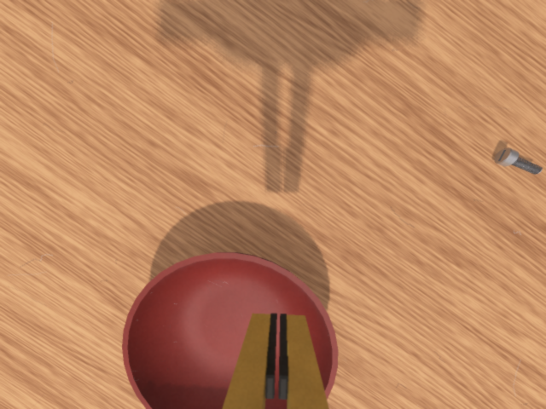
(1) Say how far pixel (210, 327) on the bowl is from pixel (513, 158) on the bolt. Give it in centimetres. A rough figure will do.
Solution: 20 cm
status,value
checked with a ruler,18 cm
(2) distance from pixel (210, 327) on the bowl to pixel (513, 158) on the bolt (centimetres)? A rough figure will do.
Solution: 18 cm
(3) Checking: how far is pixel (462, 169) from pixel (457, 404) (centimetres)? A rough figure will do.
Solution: 14 cm
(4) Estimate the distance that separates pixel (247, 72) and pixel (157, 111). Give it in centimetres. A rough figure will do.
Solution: 5 cm
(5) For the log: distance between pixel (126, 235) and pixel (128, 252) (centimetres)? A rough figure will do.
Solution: 1 cm
